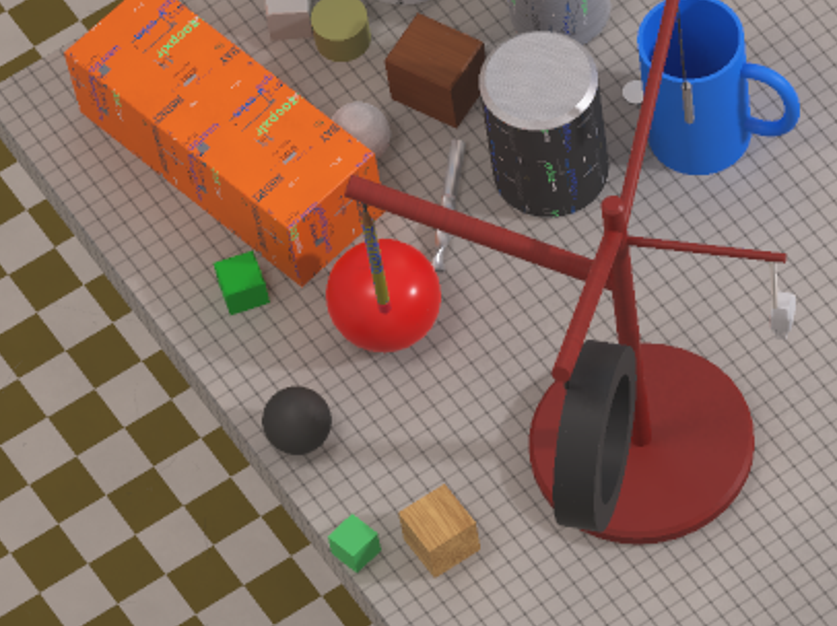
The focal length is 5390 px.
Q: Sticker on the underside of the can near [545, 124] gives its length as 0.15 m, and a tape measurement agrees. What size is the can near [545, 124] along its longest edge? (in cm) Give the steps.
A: Actual span ≈ 15.0 cm (given)
Answer: 15.0 cm
